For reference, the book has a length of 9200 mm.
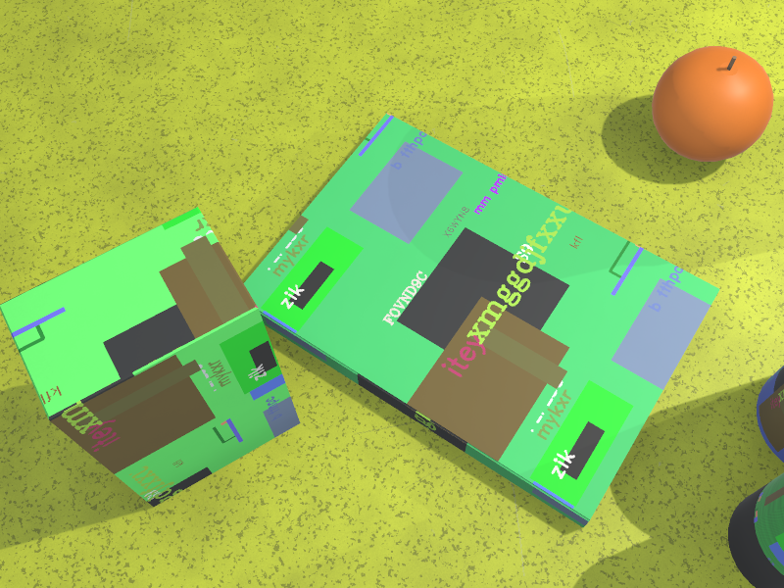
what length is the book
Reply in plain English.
It looks closer to 243 mm, so I'd double-check that 9200 mm.

